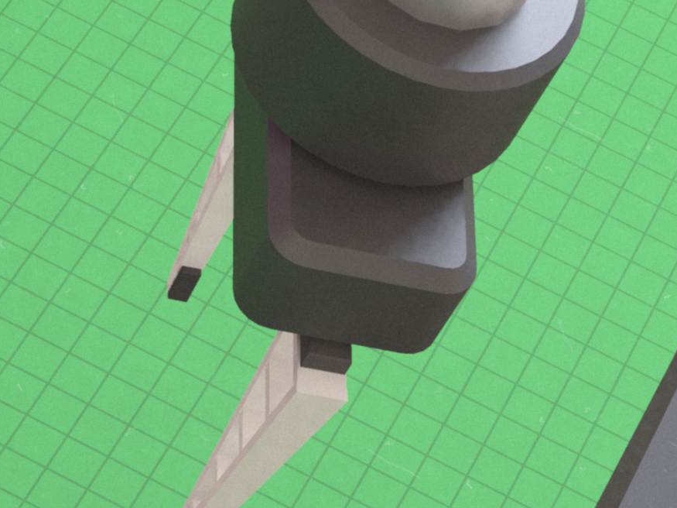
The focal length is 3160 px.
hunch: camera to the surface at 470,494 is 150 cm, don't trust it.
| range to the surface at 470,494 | 193.5 cm. |
